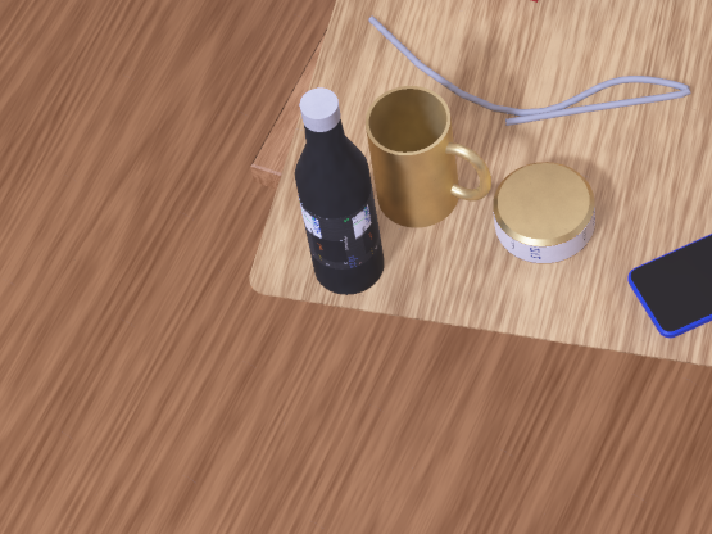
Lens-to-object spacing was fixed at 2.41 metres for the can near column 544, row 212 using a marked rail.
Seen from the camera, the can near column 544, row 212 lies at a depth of 2.41 metres.
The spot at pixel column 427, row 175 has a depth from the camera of 2.39 metres.
